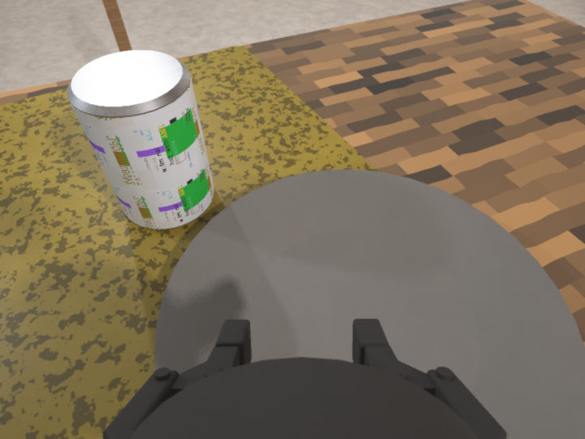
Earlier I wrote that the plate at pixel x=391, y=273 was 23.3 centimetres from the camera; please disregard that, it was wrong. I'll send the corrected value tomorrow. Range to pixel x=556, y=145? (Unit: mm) 370
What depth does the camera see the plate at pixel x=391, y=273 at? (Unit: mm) 268
